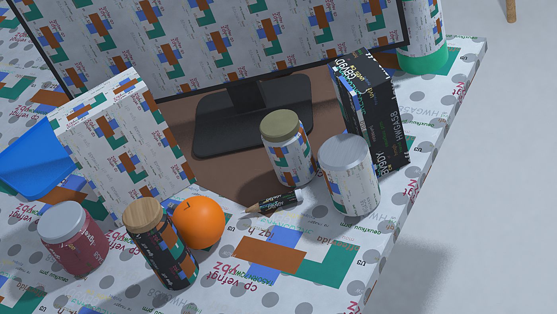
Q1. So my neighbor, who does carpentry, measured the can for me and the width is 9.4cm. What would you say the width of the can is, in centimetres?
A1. 9.4cm

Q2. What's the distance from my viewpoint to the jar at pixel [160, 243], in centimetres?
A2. 128.9cm

